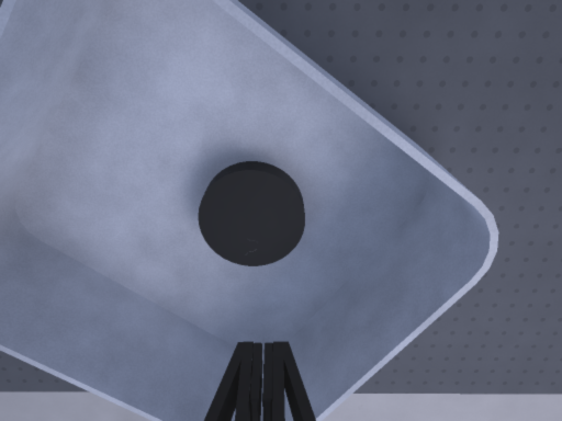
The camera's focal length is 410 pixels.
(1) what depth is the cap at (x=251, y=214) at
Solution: 0.197 metres.
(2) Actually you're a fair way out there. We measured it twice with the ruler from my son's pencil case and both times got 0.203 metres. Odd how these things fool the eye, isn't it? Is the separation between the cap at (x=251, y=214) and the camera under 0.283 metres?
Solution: Yes.
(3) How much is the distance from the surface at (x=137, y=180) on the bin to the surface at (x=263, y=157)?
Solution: 0.067 metres.
